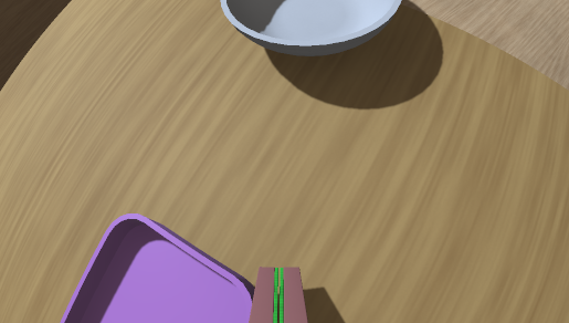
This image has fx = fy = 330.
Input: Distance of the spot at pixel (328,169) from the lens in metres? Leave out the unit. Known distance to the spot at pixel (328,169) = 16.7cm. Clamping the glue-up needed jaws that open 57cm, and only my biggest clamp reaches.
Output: 0.167
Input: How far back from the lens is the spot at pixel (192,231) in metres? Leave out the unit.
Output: 0.165
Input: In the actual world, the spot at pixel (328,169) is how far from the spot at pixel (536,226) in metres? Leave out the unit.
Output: 0.12
